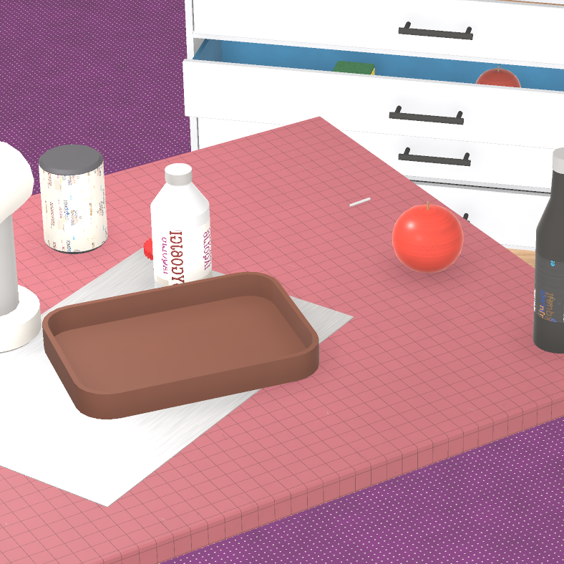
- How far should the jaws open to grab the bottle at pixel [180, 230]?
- Close to 6 centimeters.
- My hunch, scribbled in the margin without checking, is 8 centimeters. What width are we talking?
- Looks like 6 centimeters.
